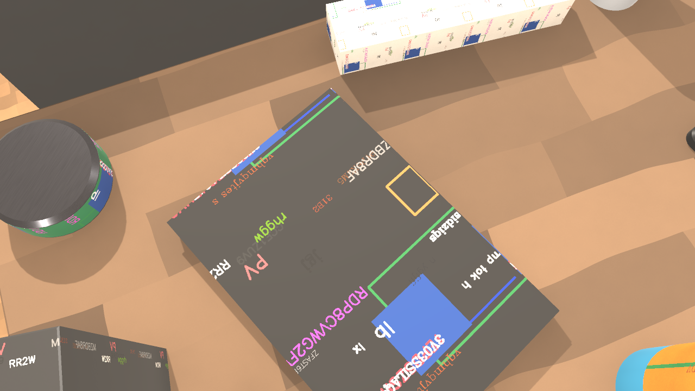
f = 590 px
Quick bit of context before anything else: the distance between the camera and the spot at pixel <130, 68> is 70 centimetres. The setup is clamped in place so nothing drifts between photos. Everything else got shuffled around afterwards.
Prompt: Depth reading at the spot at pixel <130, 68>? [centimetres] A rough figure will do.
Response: 70 centimetres

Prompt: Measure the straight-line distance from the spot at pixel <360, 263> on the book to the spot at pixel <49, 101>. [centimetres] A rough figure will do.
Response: ~48 centimetres

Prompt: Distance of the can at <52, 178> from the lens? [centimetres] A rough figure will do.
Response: ~43 centimetres

